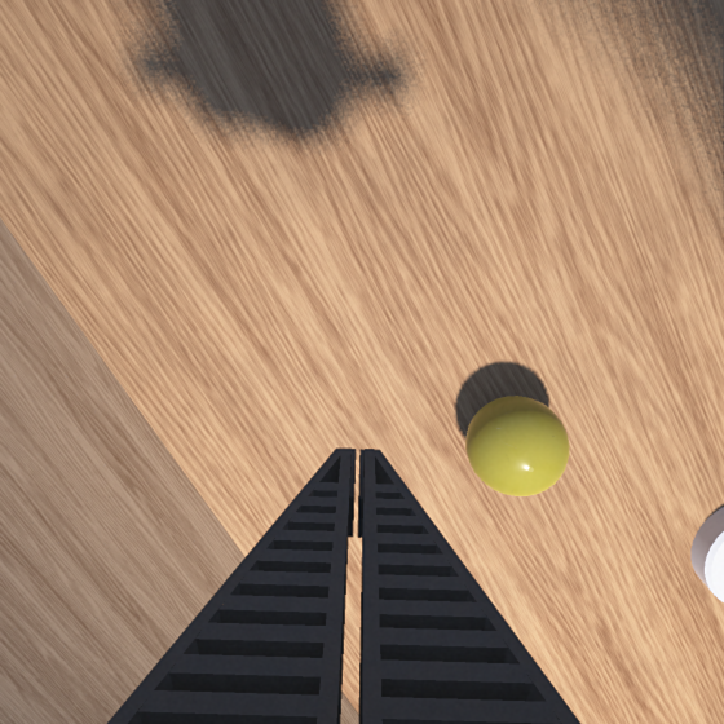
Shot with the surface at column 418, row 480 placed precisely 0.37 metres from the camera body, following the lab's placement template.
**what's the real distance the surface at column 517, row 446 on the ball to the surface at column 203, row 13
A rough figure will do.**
Straight line: 0.32 metres.

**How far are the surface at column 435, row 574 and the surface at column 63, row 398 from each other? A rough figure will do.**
I get 1.42 metres.

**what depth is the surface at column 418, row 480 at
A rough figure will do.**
The camera is 0.37 metres from the surface at column 418, row 480.

